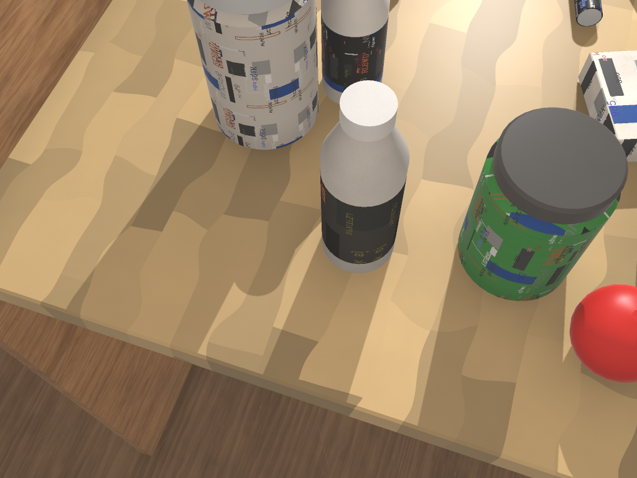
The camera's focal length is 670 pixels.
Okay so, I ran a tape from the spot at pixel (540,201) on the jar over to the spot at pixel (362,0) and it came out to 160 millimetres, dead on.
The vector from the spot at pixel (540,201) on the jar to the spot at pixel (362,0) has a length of 160 millimetres.
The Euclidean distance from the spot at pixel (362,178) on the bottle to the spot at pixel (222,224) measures 129 millimetres.
